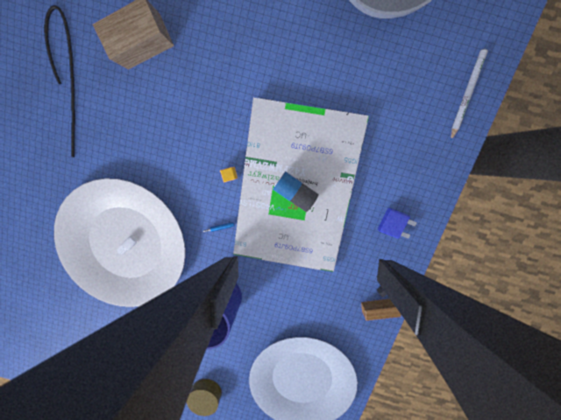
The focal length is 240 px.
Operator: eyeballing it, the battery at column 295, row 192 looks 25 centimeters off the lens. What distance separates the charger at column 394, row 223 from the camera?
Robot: 37.2 centimeters
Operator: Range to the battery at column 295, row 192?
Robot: 33.7 centimeters
